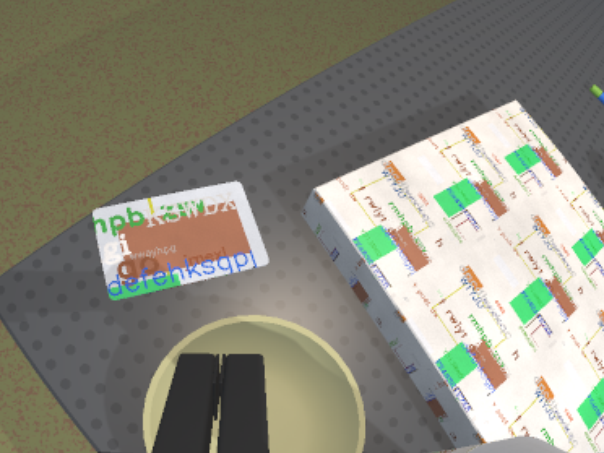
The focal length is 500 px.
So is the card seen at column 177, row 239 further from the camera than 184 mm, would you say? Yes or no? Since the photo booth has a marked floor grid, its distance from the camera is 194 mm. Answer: yes
